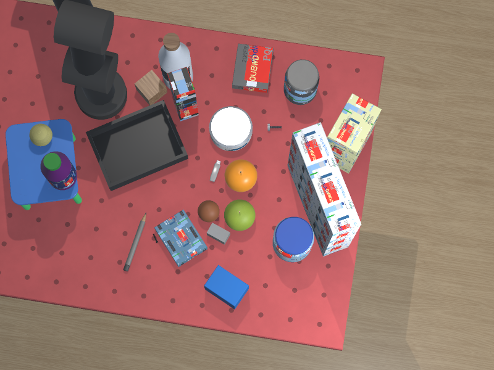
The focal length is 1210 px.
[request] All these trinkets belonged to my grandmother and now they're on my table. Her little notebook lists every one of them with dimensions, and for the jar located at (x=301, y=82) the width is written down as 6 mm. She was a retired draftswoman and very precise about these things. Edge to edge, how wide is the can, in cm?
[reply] I'd say 8cm.
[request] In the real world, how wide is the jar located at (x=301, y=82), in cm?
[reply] I think there's been a mix-up: it looks like 6cm, not 6 mm.
